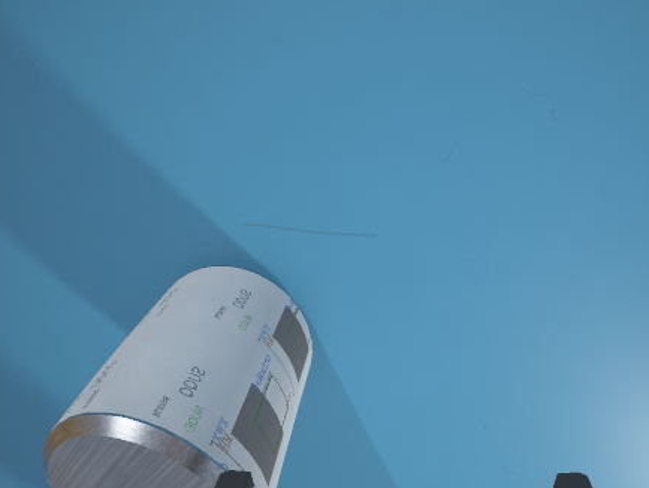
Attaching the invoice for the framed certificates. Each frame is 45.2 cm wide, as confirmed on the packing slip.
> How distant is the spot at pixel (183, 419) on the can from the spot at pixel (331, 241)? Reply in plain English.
Straight-line distance, the spot at pixel (183, 419) on the can to the spot at pixel (331, 241): 10.4 cm.
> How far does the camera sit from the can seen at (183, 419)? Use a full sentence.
The distance between the lens and the can seen at (183, 419) is 13.4 cm.
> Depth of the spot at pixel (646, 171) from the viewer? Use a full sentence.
Seen from the camera, the spot at pixel (646, 171) lies at a depth of 18.5 cm.
